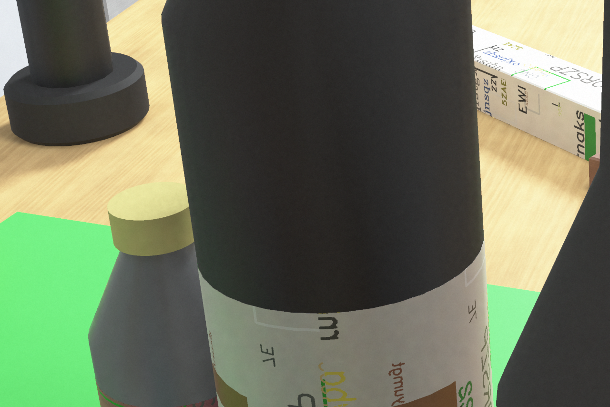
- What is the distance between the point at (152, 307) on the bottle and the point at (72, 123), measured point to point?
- 19.3 inches
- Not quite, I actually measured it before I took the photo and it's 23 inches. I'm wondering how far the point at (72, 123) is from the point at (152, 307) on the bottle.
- 23 inches
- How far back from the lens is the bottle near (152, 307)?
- 22.6 inches
